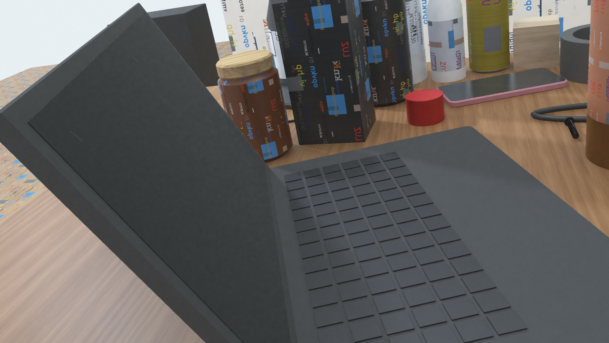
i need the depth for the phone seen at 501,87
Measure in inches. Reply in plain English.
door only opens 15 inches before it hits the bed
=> Relative to the camera, the phone seen at 501,87 sits at a depth of 26.1 inches.
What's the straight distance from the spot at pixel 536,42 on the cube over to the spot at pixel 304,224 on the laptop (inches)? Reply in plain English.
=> Measured in 3D, the distance from the spot at pixel 536,42 on the cube to the spot at pixel 304,224 on the laptop is 18 inches.
